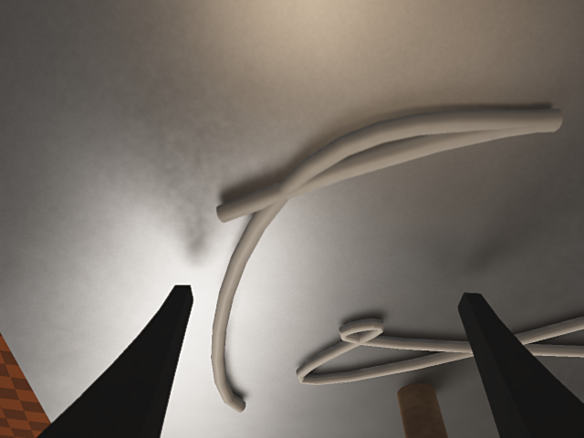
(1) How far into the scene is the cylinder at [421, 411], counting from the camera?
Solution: Roughly 160 mm.
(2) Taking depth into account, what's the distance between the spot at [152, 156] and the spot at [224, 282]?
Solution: Around 46 mm, point to point.
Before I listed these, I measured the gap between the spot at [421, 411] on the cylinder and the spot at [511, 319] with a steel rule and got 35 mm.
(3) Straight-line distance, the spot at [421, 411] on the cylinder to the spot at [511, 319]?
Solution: It comes to 35 mm.
